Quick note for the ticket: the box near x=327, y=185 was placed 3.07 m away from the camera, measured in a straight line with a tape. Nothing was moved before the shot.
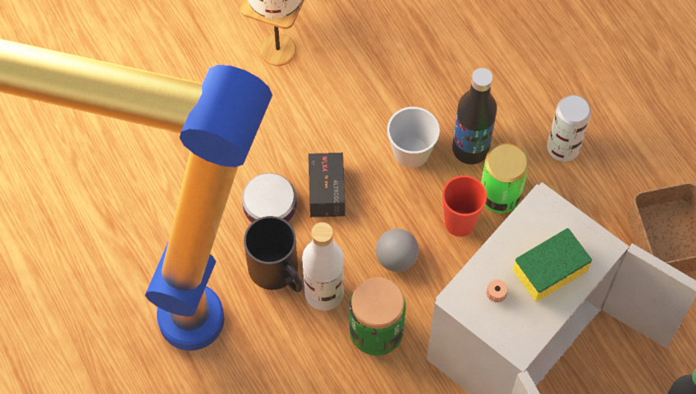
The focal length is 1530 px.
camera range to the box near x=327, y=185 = 3.07 m
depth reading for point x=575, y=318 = 3 m
